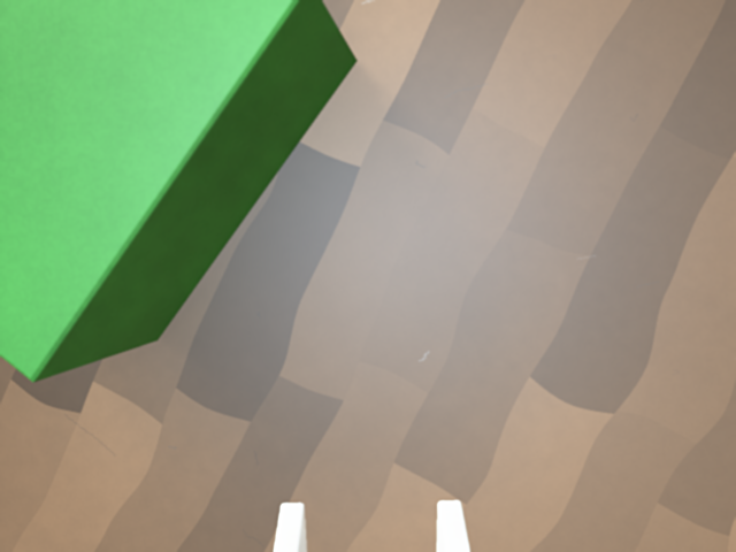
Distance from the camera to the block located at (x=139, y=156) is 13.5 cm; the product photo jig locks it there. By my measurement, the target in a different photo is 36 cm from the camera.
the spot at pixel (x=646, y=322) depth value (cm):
18.3
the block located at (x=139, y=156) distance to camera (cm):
13.5
